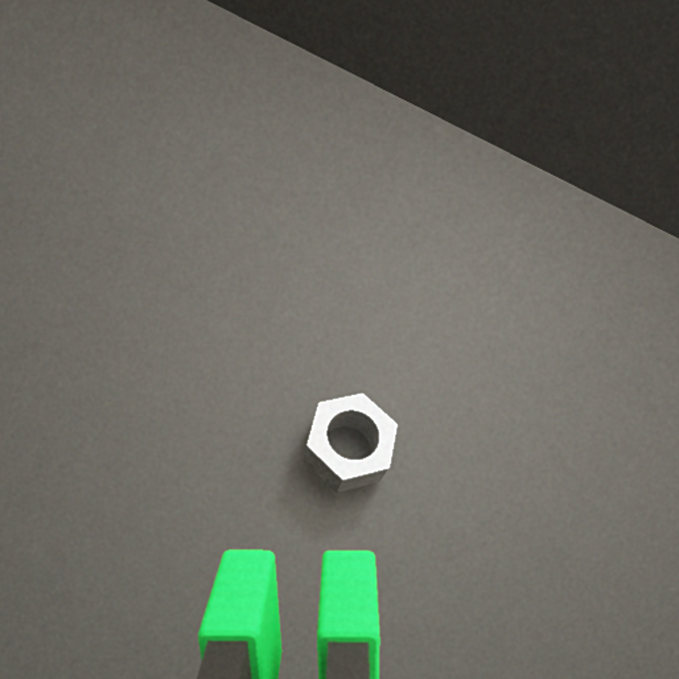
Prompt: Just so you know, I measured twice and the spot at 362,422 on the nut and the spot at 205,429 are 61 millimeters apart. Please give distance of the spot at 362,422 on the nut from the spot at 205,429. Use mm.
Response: 61

